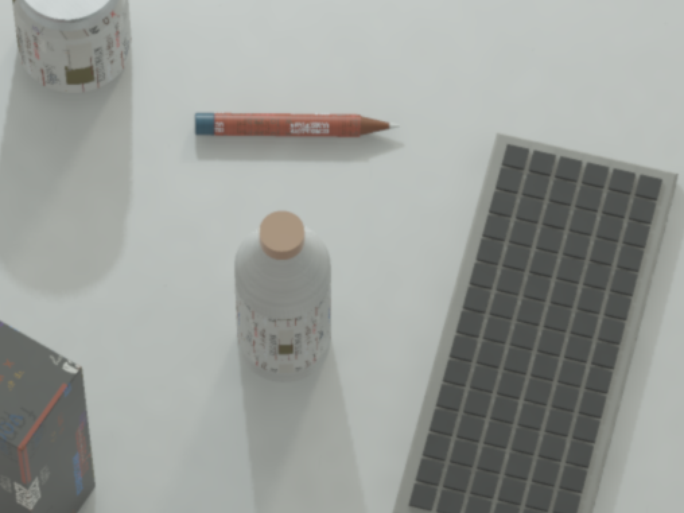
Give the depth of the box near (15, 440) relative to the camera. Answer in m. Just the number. 3.02
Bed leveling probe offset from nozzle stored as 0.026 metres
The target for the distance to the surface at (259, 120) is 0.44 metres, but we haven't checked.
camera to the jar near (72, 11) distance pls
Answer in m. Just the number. 3.26
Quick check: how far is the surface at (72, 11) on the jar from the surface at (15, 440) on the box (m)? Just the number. 0.37
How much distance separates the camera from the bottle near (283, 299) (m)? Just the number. 3.14
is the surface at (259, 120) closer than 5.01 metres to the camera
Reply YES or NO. YES.
